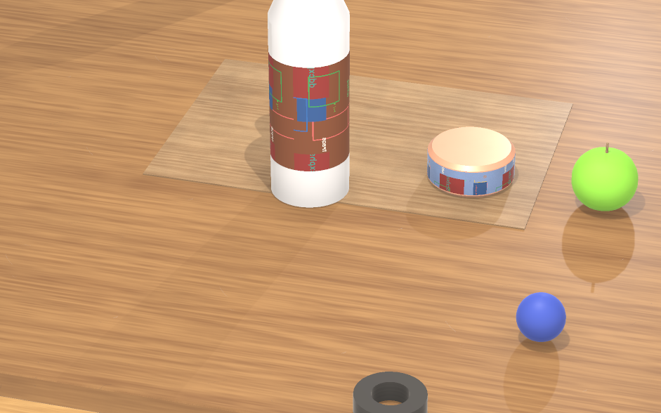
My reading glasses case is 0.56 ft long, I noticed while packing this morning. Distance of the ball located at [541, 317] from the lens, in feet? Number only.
5.7
